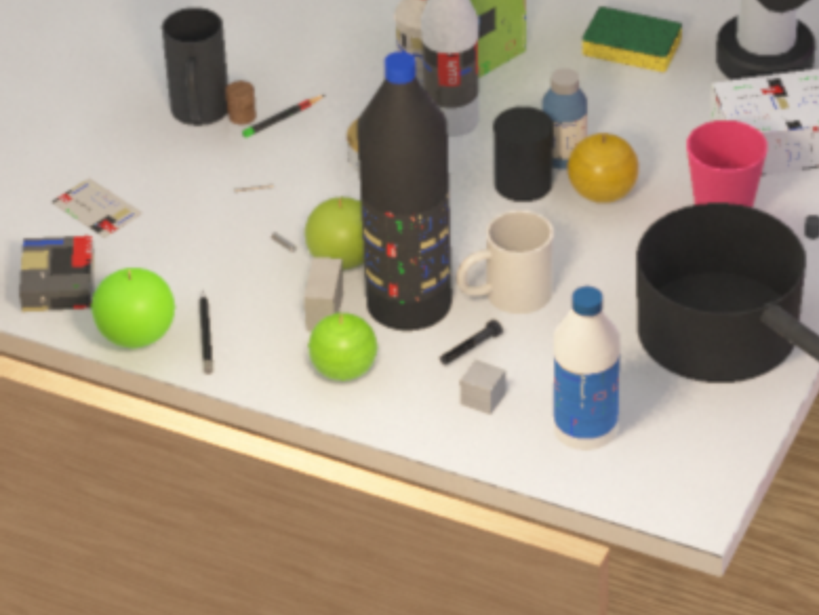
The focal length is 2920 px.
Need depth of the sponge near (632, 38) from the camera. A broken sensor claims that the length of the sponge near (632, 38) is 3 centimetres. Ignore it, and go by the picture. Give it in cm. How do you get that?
Physical size ≈ 10.7 cm
Opposite edges: (586, 29), (676, 48)
Size in pixels = √((676 - 586)² + (48 - 29)²) = 92 px
Depth = focal length × physical size / size in pixels = 2920 × 10.7 / 92 = 339.6 cm
